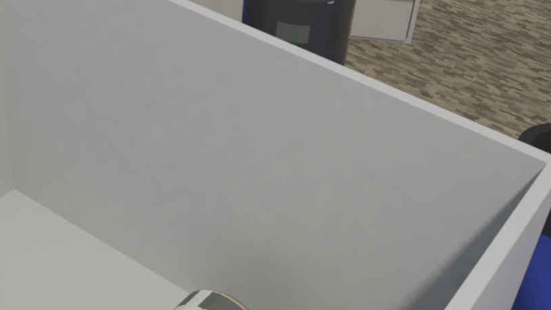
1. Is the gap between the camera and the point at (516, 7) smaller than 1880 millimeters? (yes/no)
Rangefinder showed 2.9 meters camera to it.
no
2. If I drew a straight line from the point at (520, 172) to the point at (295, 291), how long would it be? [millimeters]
219 millimeters
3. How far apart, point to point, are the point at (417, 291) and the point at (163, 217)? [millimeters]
221 millimeters
